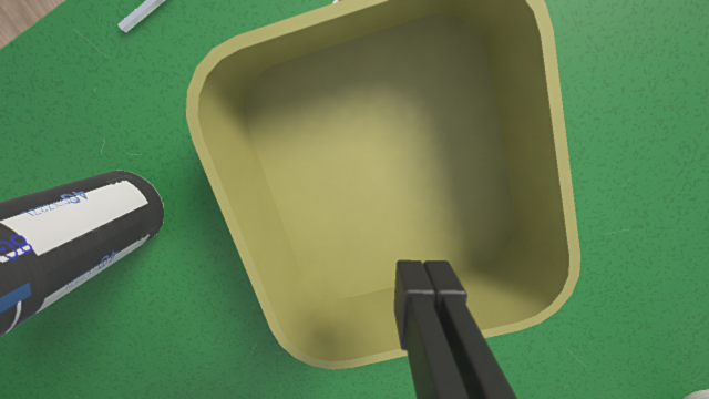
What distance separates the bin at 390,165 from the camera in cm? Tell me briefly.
The camera is separated from the bin at 390,165 by 22.6 cm.
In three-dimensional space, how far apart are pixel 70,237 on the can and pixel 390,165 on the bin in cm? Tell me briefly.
Straight-line distance, pixel 70,237 on the can to pixel 390,165 on the bin: 17.6 cm.
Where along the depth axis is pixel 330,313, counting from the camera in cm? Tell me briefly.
Along the camera's viewing axis, pixel 330,313 is 23.5 cm out.
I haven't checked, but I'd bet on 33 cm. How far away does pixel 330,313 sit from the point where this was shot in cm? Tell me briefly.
The depth of pixel 330,313 is 23.5 cm.
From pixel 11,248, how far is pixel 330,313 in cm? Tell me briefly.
From pixel 11,248 to pixel 330,313 it is 16.6 cm.
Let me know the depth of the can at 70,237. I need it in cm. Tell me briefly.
Measured from the camera, the can at 70,237 is 16.2 cm away.
